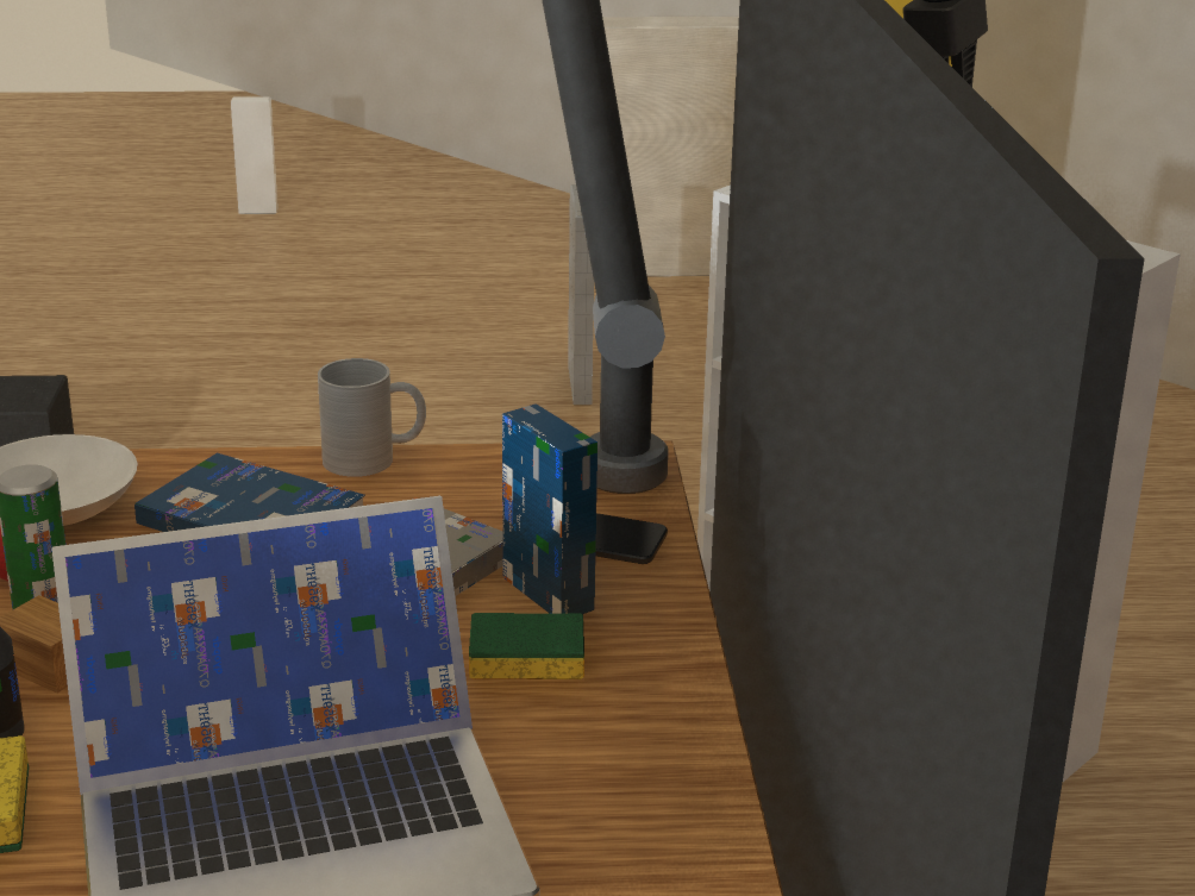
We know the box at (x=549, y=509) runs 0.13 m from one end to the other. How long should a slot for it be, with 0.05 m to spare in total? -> 0.18 m
